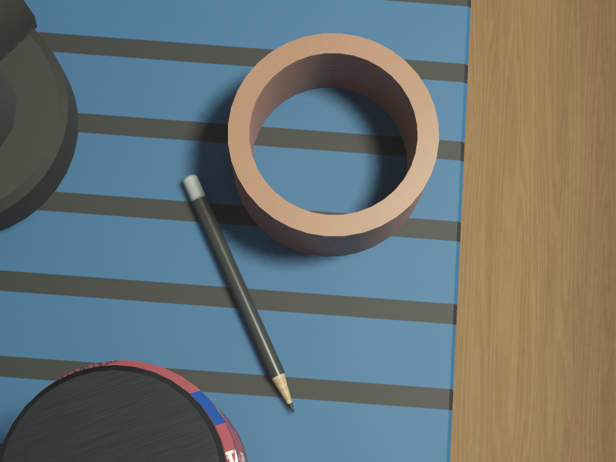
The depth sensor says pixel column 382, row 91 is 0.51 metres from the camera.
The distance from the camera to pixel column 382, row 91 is 0.51 metres.
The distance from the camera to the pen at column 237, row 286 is 0.504 metres.
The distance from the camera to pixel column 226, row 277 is 0.506 metres.
